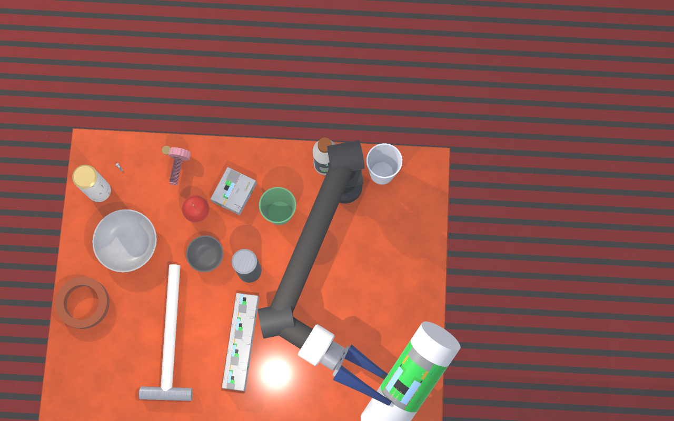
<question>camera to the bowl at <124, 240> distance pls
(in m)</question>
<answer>2.11</answer>
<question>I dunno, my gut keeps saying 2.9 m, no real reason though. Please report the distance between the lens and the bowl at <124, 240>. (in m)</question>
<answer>2.11</answer>
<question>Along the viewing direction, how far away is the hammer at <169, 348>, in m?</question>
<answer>2.04</answer>
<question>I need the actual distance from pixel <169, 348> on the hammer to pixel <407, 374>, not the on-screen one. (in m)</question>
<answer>0.54</answer>
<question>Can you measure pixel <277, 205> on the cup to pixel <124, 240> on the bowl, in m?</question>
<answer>0.35</answer>
